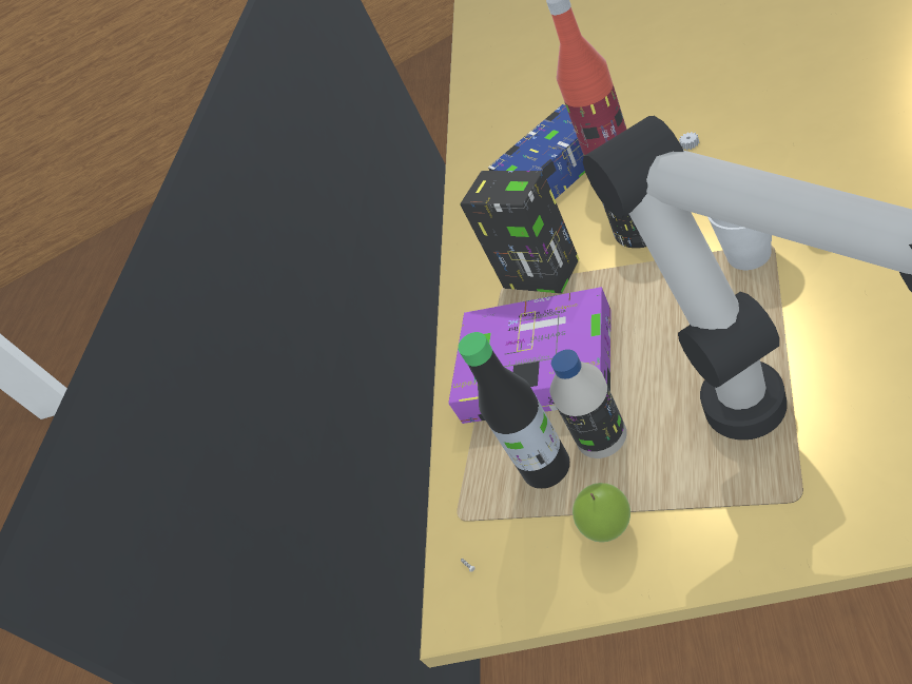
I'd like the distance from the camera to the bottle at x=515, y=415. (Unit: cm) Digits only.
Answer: 83.4
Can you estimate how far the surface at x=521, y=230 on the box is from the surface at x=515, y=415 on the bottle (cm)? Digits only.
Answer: 31.4
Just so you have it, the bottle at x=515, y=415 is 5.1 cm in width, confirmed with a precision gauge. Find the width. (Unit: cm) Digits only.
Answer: 5.1
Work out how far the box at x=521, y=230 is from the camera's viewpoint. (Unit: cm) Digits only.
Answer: 96.6
